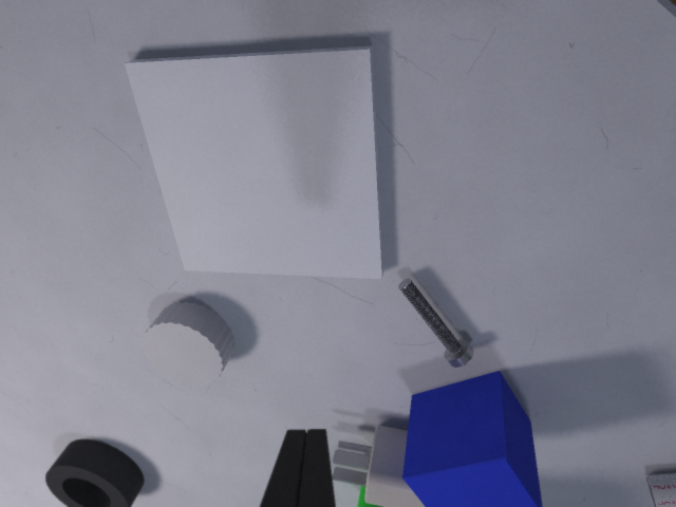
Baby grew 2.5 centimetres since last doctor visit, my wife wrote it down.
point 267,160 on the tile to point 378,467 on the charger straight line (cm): 14.3
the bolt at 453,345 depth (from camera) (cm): 20.6
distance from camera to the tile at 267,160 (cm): 18.2
